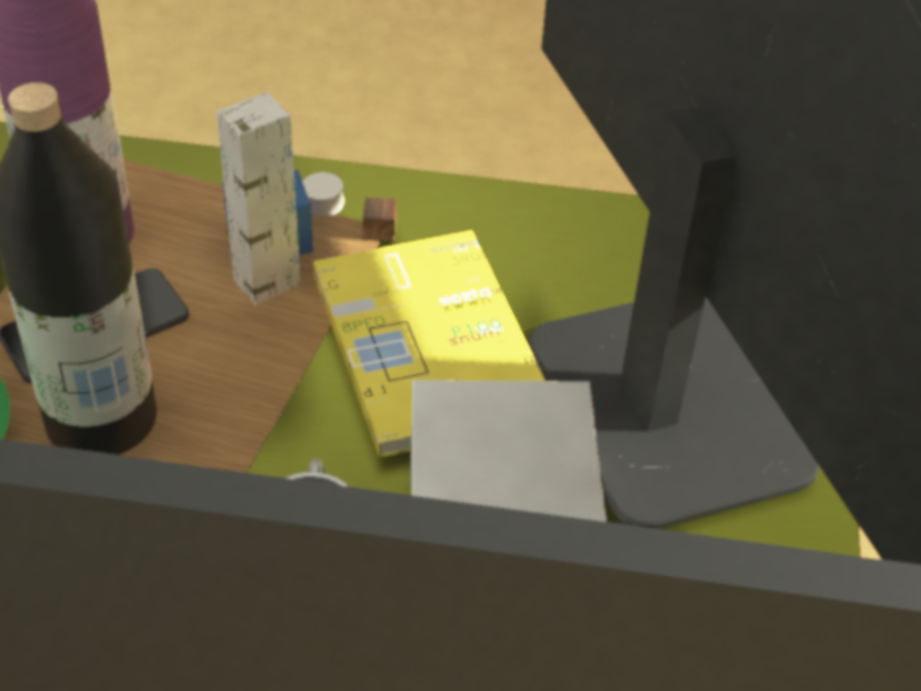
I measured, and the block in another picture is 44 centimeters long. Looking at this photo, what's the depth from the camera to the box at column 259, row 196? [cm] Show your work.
Physical size ≈ 5.6 cm
Opposite edges: (225, 202), (295, 194)
Apparent size = √((295 − 225)² + (202 − 194)²) = 70 px
Focal length ≈ 1440 px
Distance from the camera = focal length × physical size / apparent size = 1440 × 5.6 / 70 = 115.2 cm
